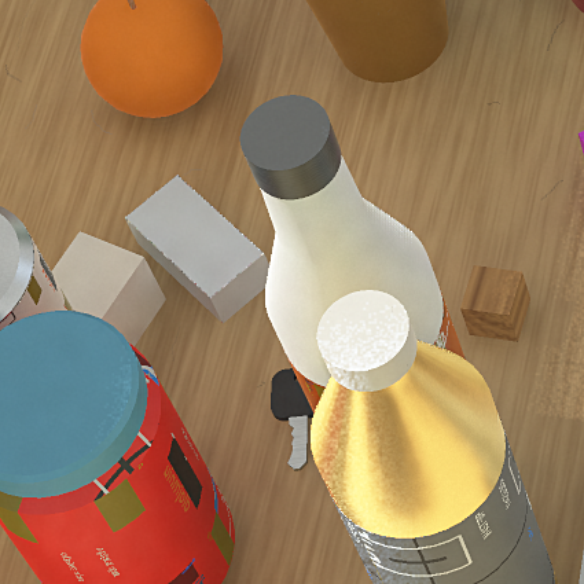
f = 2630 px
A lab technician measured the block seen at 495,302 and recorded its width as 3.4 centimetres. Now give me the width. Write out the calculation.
True size ≈ 3.4 cm (as stated)
There's nothing to calculate: the width is 3.4 cm.
